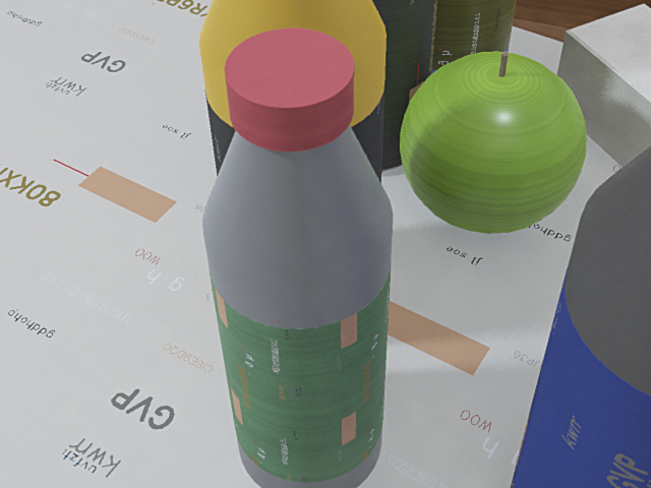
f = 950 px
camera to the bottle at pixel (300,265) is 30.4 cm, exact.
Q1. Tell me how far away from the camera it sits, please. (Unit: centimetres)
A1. 30.4 cm

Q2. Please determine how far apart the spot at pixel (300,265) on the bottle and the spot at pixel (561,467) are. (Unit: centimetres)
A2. about 12 cm

